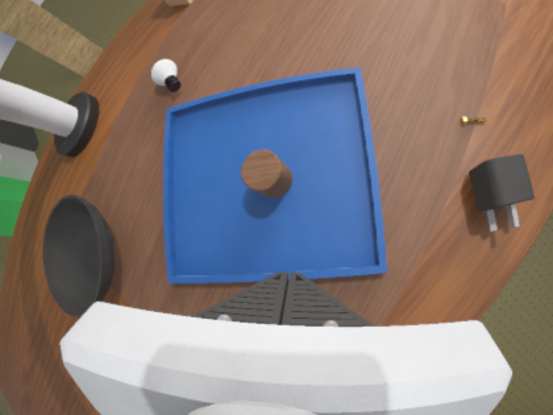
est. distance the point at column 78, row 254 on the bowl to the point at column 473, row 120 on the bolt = 442 mm.
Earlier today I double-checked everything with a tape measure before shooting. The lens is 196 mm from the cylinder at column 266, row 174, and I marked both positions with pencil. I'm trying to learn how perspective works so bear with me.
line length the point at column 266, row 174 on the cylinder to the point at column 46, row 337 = 452 mm.
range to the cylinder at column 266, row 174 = 196 mm.
